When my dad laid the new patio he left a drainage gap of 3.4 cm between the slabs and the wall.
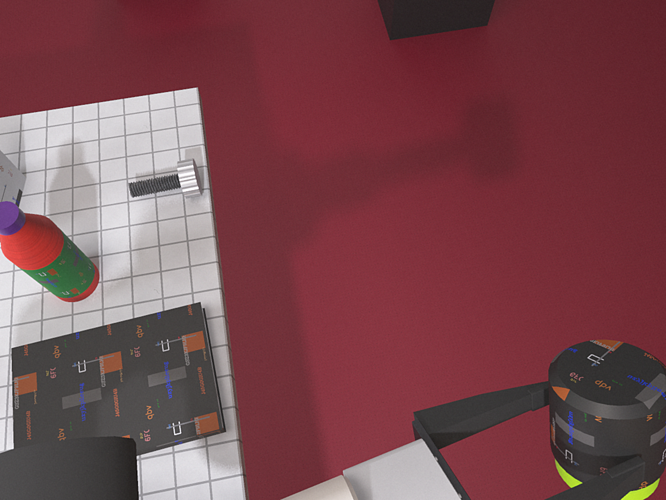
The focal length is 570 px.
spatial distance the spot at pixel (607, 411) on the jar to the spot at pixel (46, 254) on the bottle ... 52 cm
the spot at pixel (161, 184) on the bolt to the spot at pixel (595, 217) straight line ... 126.2 cm
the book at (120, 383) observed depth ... 61 cm
